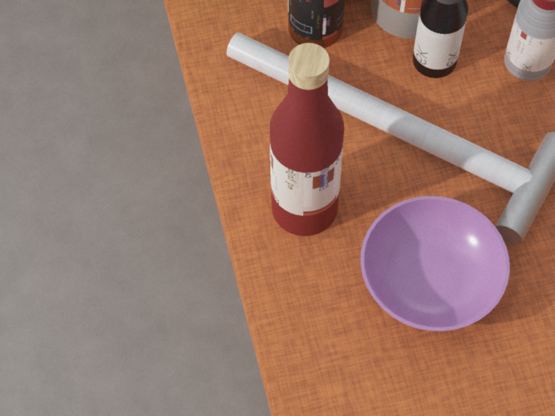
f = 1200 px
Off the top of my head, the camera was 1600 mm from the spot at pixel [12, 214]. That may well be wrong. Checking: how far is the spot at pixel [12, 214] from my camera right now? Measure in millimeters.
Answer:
Approximately 1906 mm.
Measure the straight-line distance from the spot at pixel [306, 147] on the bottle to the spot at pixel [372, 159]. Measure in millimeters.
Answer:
Approximately 179 mm.
